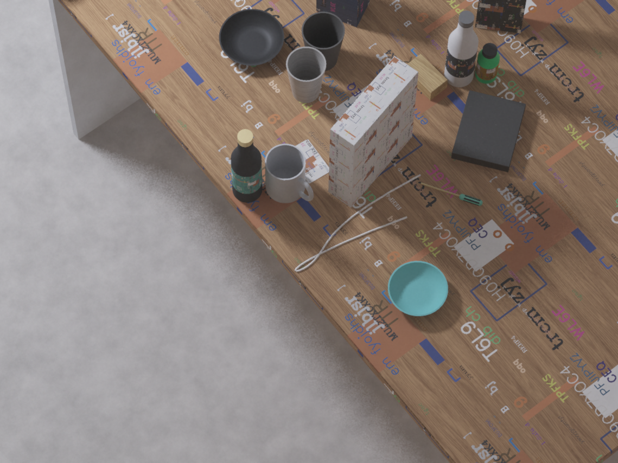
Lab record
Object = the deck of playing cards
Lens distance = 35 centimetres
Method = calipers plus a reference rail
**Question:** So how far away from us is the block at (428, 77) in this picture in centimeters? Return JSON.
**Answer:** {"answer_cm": 467}

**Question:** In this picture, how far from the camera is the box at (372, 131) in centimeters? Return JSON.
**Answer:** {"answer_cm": 438}

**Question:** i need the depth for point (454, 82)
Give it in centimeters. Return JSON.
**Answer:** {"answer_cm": 468}

